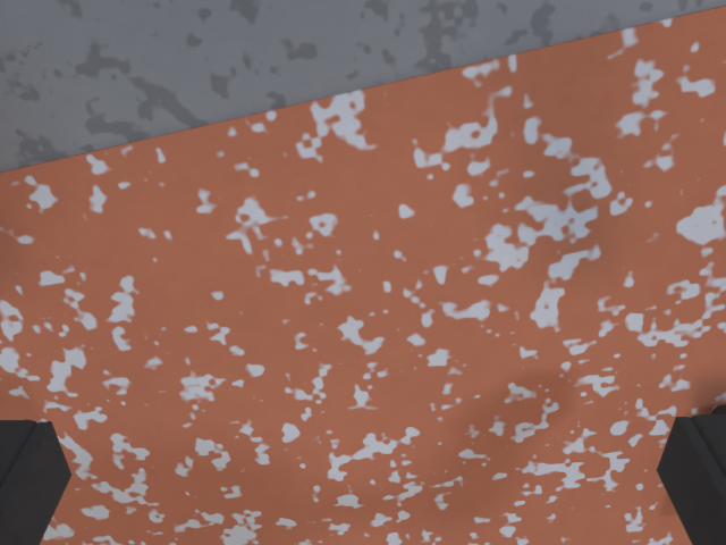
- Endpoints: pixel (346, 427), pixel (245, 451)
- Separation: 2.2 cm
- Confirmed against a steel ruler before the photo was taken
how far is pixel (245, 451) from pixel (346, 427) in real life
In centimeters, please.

2.2 centimetres

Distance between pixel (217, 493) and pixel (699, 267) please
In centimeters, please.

It comes to 10.6 centimetres.

